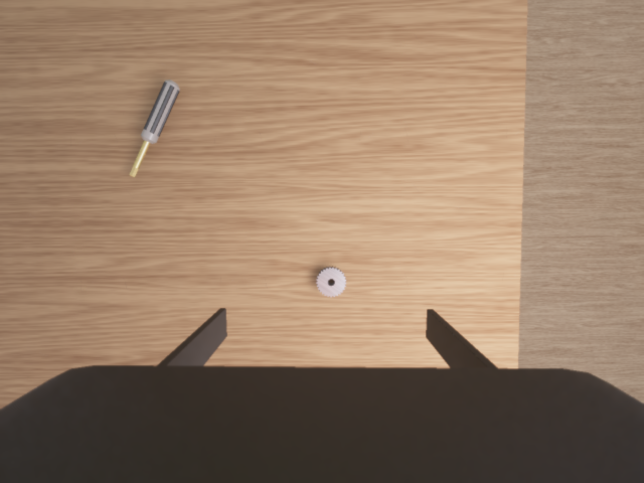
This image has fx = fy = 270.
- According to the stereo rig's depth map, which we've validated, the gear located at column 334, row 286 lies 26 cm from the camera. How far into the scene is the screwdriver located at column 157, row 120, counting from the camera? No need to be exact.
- 25 cm.
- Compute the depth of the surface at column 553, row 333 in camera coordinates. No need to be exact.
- 110 cm.
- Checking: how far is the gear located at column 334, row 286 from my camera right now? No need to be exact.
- 26 cm.
